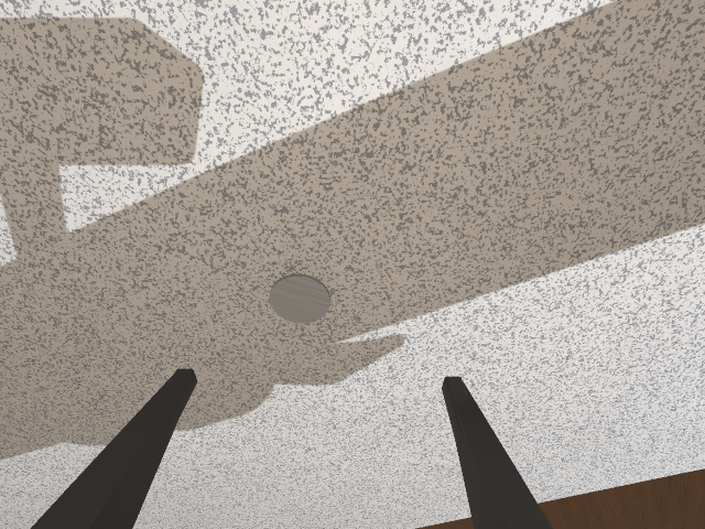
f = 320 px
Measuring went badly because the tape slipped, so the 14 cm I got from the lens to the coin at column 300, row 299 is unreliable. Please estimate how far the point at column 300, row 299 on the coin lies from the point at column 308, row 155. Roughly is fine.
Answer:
Somewhere around 6 cm.
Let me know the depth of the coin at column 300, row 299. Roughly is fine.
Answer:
13 cm, roughly.
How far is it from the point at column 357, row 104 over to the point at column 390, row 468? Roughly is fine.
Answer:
They're about 22 cm apart.
